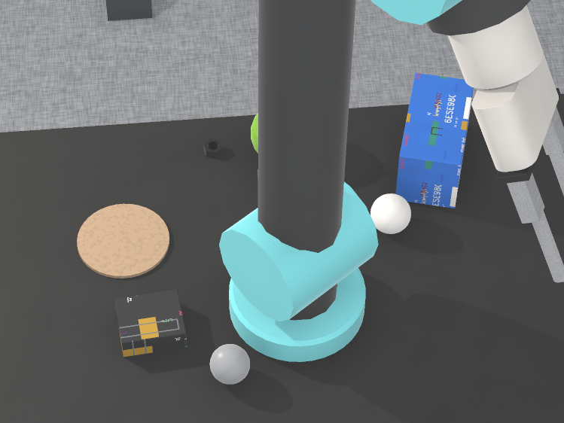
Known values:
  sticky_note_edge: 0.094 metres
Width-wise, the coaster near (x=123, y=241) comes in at 0.1 metres.
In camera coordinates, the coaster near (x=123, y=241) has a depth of 1.76 metres.
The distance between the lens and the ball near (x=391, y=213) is 1.73 metres.
